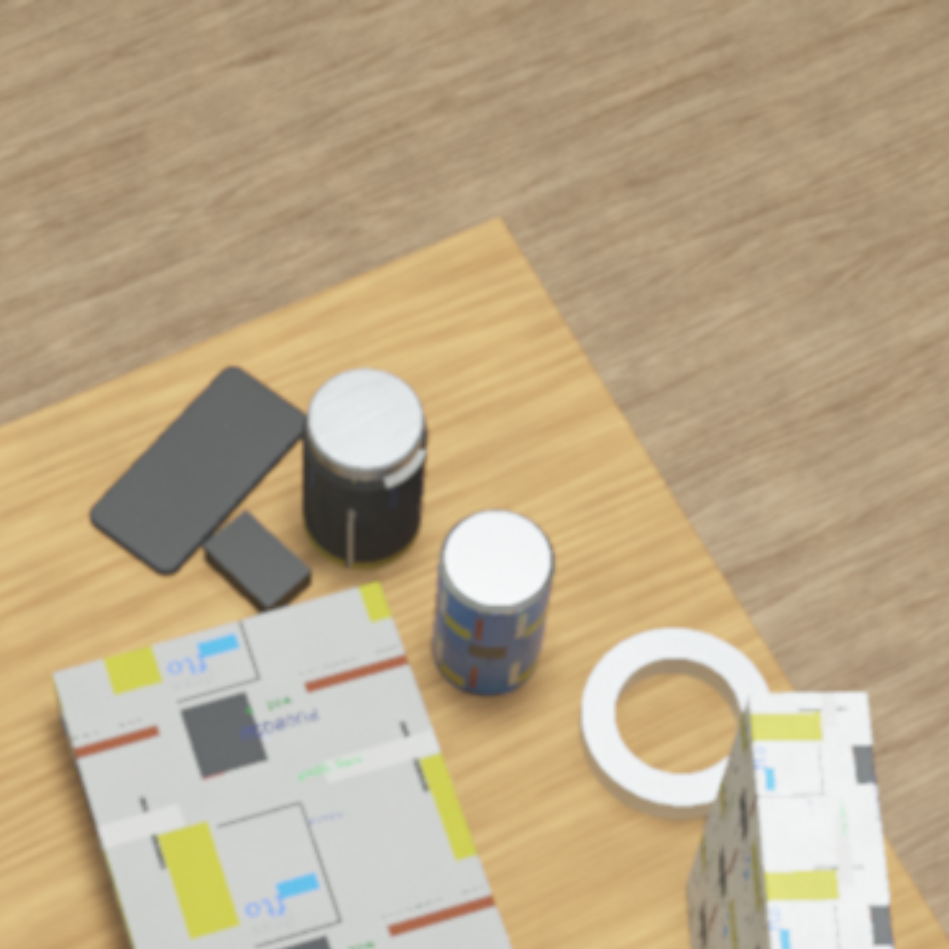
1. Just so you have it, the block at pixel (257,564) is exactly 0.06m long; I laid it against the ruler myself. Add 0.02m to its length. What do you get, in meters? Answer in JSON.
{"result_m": 0.08}
